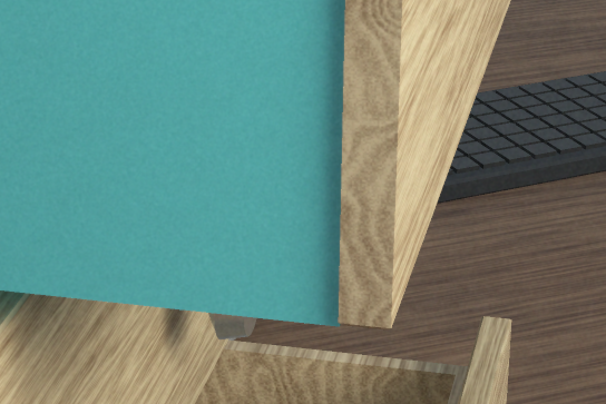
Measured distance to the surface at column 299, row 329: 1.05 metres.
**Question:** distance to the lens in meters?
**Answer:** 1.05 metres

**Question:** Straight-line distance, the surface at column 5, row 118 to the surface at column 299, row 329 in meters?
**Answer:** 0.62 metres

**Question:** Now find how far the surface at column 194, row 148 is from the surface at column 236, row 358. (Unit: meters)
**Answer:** 0.37 metres

